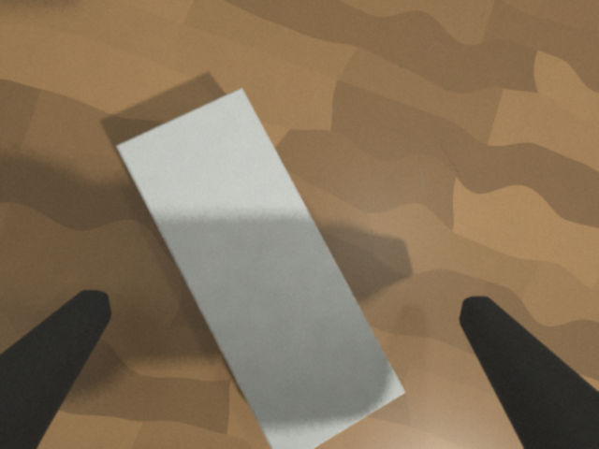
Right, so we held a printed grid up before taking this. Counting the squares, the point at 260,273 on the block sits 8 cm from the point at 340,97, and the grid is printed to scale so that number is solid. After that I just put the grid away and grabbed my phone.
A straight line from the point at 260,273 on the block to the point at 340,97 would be 8 cm long.
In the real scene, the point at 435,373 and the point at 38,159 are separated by 16 cm, point to point.
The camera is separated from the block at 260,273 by 14 cm.
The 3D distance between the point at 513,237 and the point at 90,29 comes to 18 cm.
